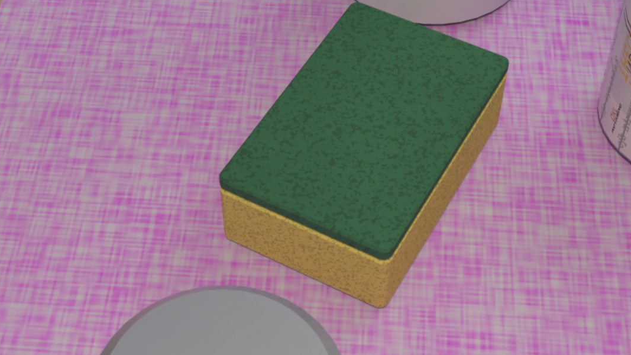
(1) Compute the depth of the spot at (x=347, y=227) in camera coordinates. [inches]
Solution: 16.9 in
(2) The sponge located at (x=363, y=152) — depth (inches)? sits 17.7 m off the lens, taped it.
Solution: 17.7 m can't be right. It looks like about 17.7 in.
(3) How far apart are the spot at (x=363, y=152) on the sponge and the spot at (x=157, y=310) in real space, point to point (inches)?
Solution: 6.3 in
